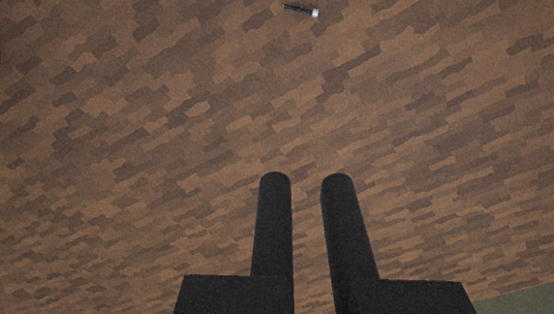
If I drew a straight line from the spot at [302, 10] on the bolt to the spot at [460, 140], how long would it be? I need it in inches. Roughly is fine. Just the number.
9
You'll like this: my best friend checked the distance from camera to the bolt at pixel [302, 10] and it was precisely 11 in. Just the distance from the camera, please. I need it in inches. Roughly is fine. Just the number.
11
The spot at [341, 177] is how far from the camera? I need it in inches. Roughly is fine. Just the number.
4
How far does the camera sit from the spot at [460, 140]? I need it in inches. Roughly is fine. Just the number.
14
